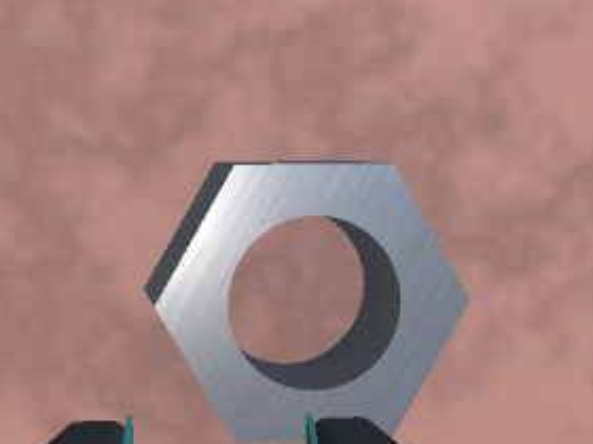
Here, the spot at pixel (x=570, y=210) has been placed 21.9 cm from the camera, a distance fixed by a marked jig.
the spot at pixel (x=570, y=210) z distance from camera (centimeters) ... 21.9
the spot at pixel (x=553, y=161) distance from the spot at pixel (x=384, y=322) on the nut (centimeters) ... 4.6
